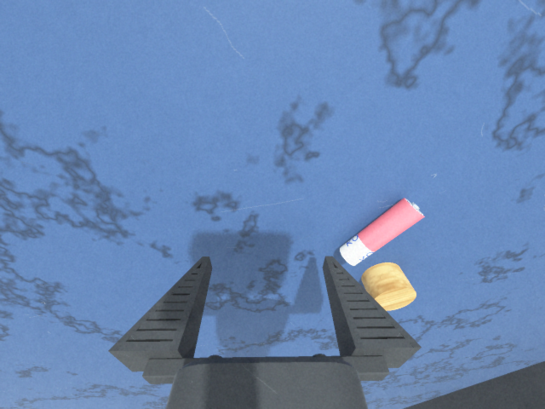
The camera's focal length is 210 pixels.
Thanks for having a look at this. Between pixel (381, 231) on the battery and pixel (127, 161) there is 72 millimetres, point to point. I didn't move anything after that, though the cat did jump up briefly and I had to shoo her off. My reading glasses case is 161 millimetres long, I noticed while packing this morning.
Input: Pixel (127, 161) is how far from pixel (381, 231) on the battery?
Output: 72 millimetres
